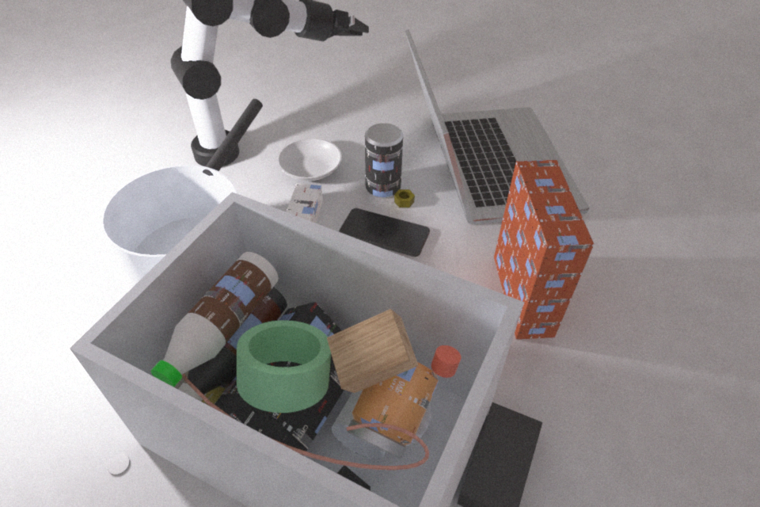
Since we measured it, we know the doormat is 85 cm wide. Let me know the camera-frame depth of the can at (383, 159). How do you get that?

Real span ≈ 6.3 cm
Opposite edges: (365, 160), (401, 160)
Apparent span = 401 − 365 = 36 px
Focal length ≈ 560 px
Distance = focal length × real span ÷ apparent span = 560 × 6.3 ÷ 36 = 98.0 cm
